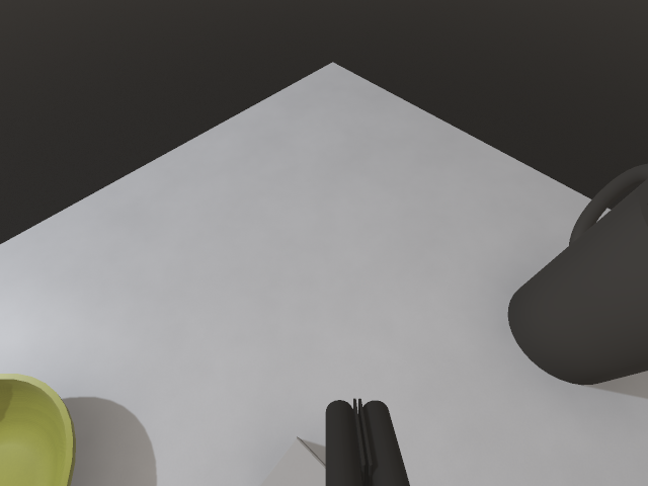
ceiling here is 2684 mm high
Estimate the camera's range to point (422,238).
262 mm
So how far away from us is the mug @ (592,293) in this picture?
154 mm
